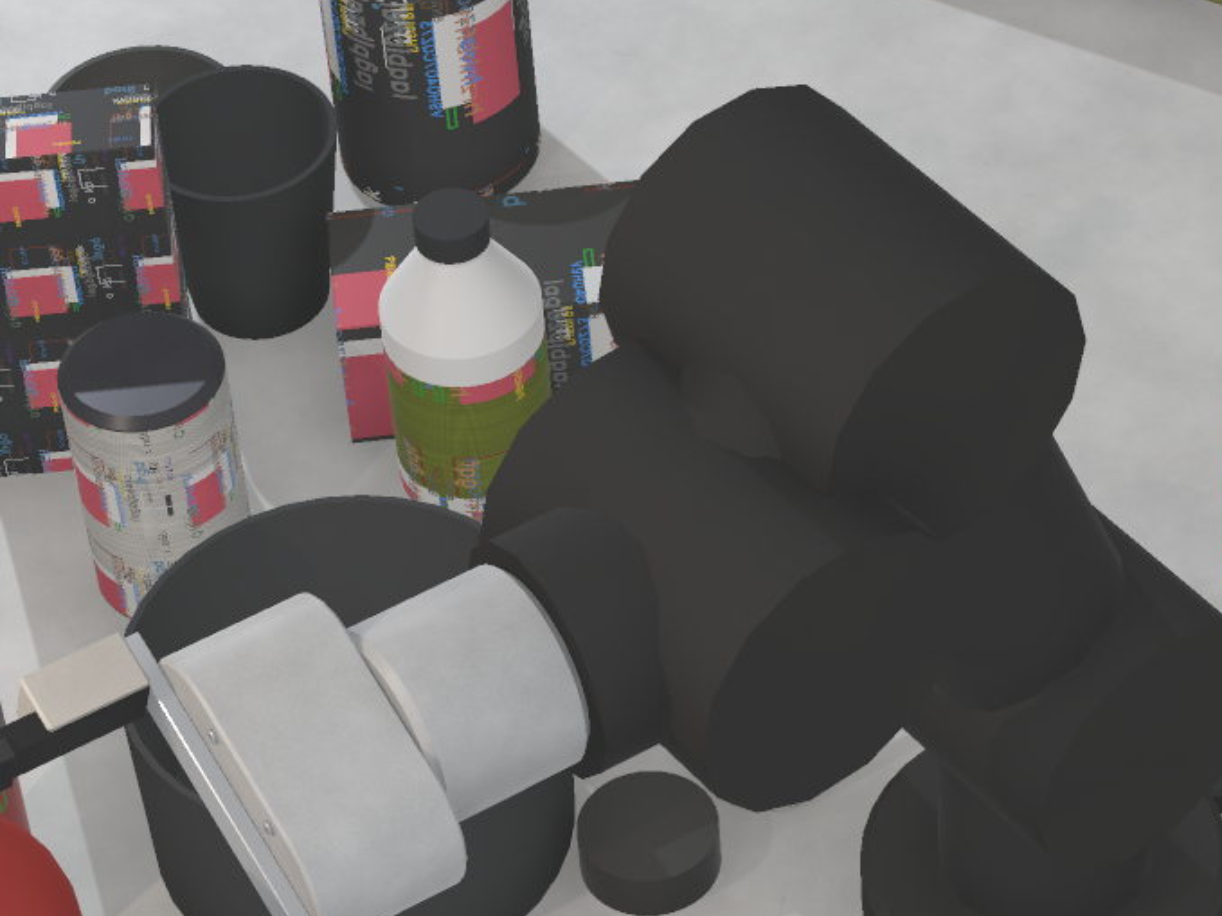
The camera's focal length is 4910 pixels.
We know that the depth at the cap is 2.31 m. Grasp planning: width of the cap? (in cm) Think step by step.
Depth ≈ 231.0 cm (given)
Opposite edges: (577, 848), (719, 838)
Size in pixels = √((719 - 577)² + (848 - 838)²) = 142 px
Actual size = depth · size in pixels / focal length = 231.0 · 142 / 4910 = 6.7 cm
